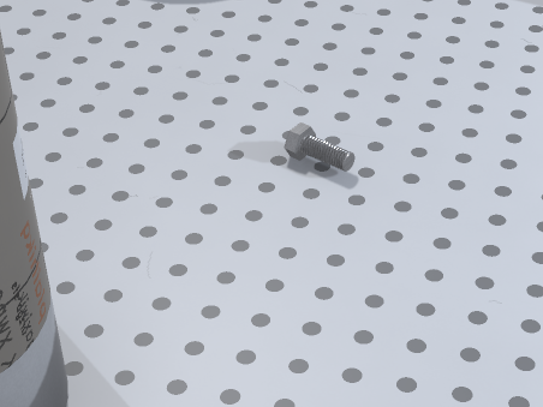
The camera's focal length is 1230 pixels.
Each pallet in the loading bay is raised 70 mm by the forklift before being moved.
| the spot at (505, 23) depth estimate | 560 mm |
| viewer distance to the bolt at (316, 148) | 474 mm |
